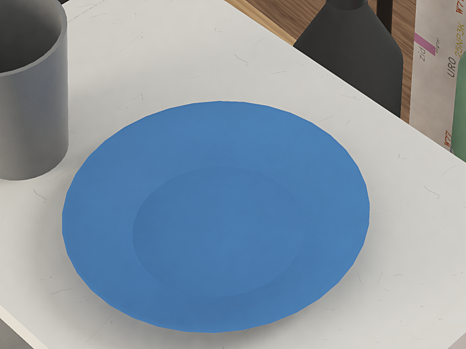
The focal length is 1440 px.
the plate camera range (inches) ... 35.3
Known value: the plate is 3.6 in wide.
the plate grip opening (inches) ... 3.6
